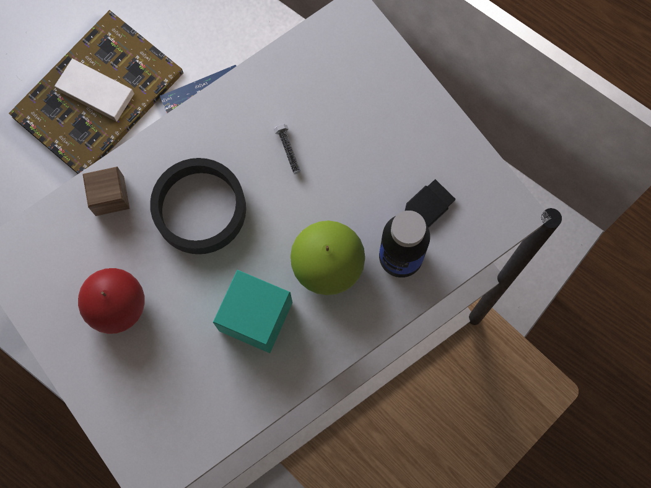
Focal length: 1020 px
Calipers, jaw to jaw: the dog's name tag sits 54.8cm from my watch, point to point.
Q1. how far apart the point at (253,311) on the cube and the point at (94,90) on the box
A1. 81.6cm.

